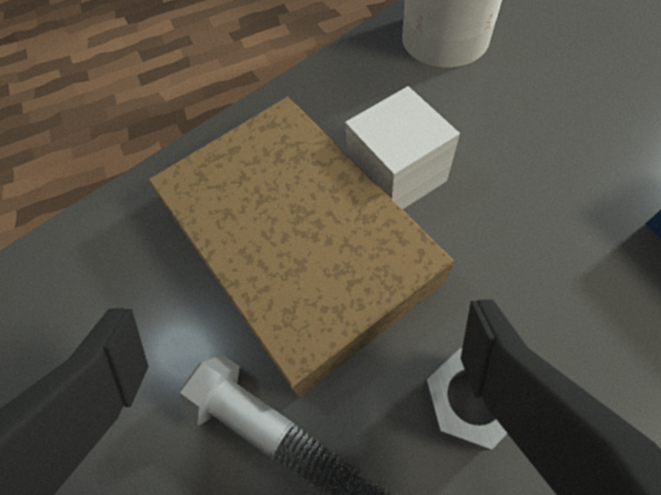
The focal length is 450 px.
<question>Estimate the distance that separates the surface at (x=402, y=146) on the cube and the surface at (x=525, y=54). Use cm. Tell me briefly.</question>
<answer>Estimated: 10.6 cm.</answer>
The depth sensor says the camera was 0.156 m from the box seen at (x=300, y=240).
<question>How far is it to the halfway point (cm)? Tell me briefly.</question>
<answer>That would be 7.8 cm.</answer>
